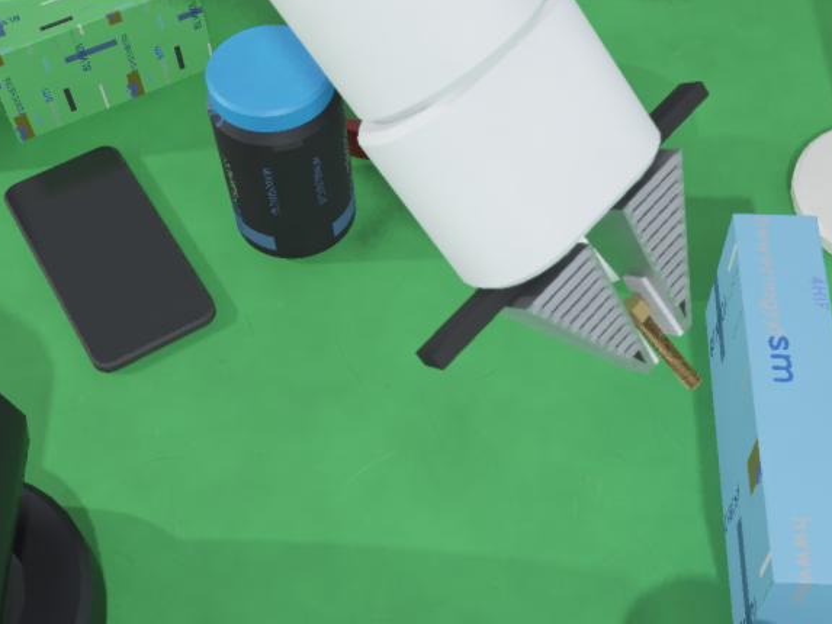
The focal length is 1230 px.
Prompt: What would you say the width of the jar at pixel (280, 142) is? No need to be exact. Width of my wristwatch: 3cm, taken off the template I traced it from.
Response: That'd be about 7cm.

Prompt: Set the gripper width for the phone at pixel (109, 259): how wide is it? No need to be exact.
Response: I'd put it at 7cm.

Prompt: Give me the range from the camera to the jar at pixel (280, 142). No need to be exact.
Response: 61cm or so.

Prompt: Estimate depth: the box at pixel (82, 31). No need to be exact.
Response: I'd say 71cm.

